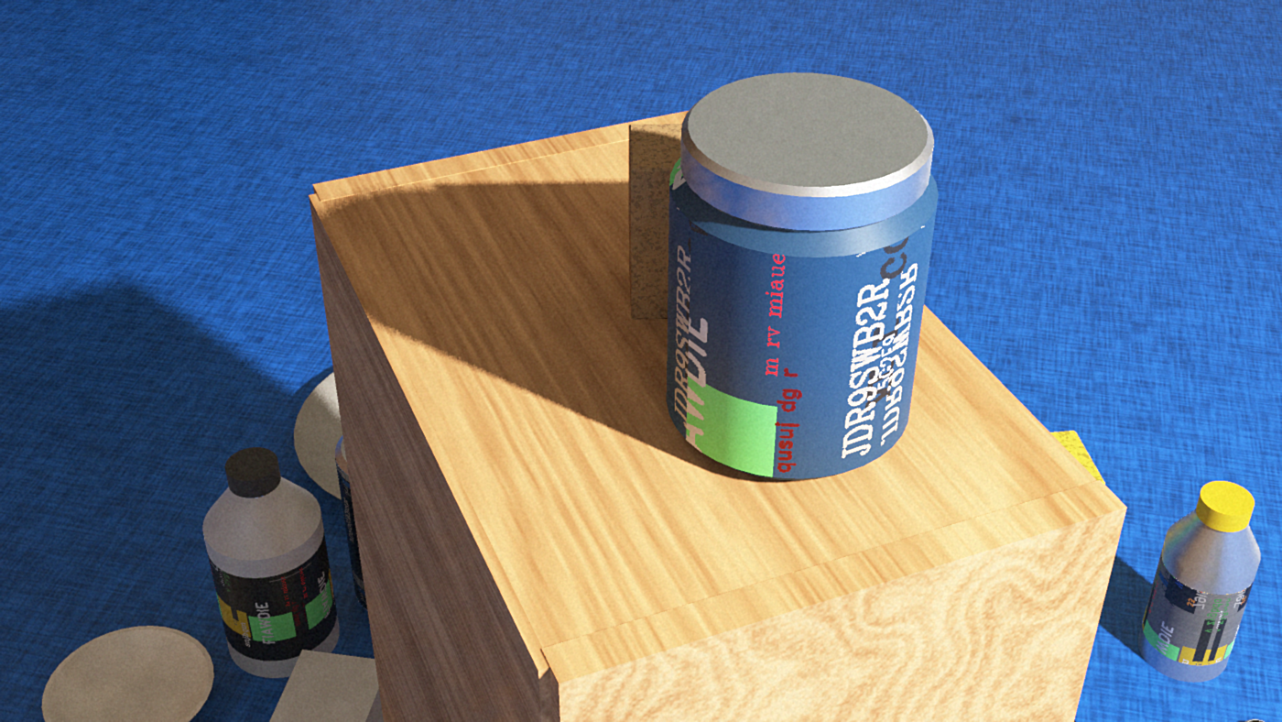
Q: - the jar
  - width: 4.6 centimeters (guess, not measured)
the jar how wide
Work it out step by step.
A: Depth ≈ 48.3 cm
Endpoints: (668, 259), (924, 293)
Span in the image = √((924 − 668)² + (293 − 259)²) = 258 px
Focal length ≈ 1580 px
Physical span = depth × span in the image / focal length = 48.3 × 258 / 1580 = 7.9 cm
